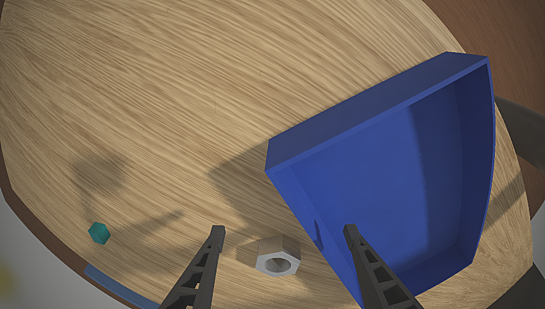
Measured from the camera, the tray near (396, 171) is 14.9 centimeters away.
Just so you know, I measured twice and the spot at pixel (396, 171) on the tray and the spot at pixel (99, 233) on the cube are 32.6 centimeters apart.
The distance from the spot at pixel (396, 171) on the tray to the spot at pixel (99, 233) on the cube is 32.6 centimeters.
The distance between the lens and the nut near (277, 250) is 17 centimeters.
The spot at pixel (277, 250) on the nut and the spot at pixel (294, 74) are 13.8 centimeters apart.
